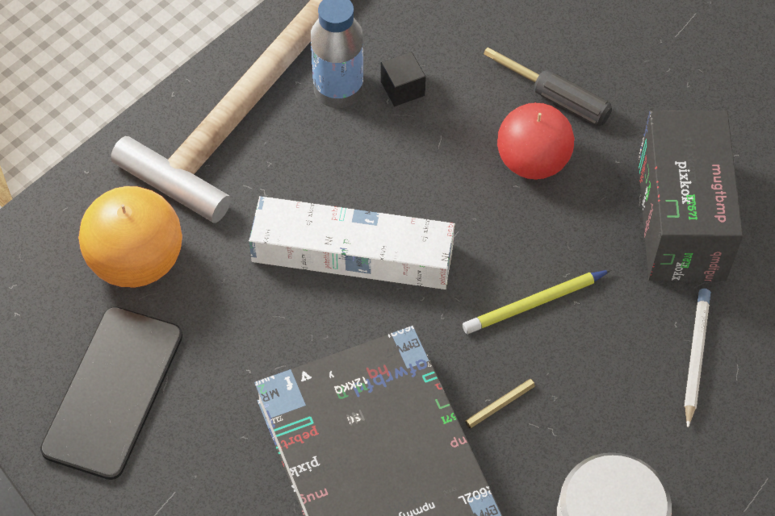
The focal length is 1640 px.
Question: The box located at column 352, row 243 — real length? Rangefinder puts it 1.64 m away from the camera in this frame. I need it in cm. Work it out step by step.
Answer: Distance from the camera = 164.0 cm (from the question)
Endpoints: (252, 228), (450, 256)
Span in pixels = √((450 - 252)² + (256 - 228)²) = 200 px
Actual span = distance from the camera · span in pixels / focal length = 164.0 · 200 / 1640 = 20.0 cm
